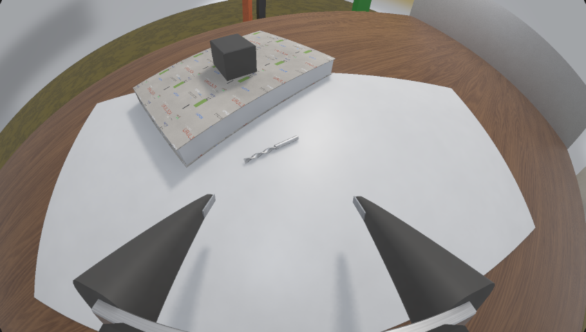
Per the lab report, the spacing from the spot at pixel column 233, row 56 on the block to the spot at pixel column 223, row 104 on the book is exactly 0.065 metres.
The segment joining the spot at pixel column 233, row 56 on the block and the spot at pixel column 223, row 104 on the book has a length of 0.065 metres.
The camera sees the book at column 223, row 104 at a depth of 0.221 metres.
